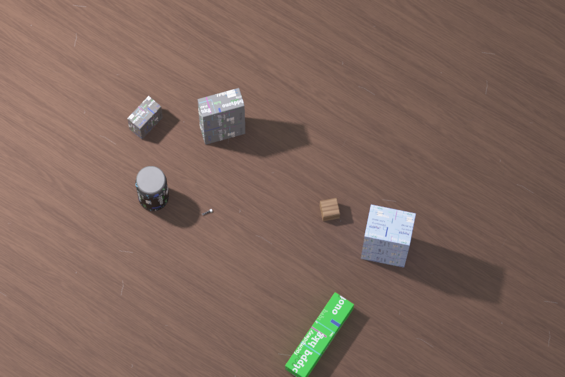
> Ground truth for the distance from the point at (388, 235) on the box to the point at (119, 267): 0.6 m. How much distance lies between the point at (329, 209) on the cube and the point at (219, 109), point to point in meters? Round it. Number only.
0.3
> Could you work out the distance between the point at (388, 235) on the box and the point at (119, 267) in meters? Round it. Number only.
0.6
